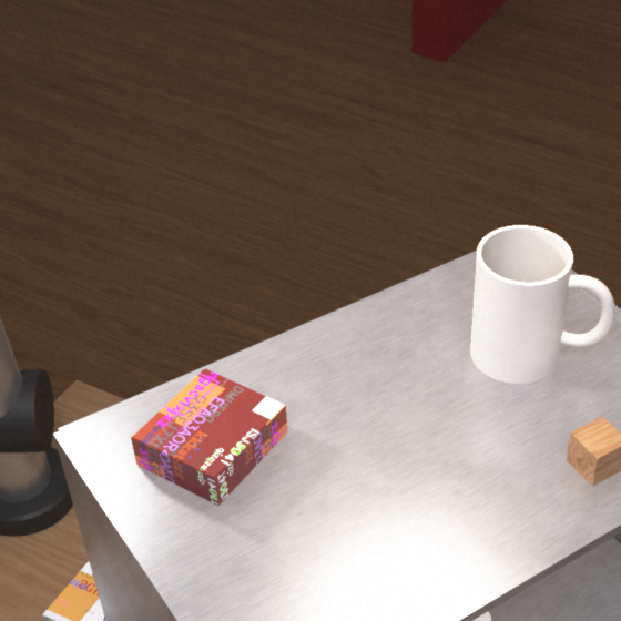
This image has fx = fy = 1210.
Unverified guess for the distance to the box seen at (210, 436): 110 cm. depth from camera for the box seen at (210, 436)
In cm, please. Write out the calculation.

Real span ≈ 8.7 cm
Opposite edges: (167, 479), (251, 390)
Apparent span = √((251 - 167)² + (479 - 390)²) = 122 px
Distance = focal length × real span / apparent span = 1210 × 8.7 / 122 = 86.3 cm
